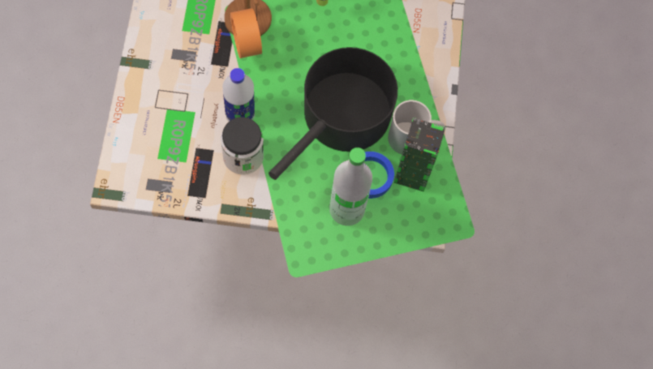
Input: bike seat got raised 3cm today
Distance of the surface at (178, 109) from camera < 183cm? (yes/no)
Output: no
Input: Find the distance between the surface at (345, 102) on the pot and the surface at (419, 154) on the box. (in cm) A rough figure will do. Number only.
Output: 30
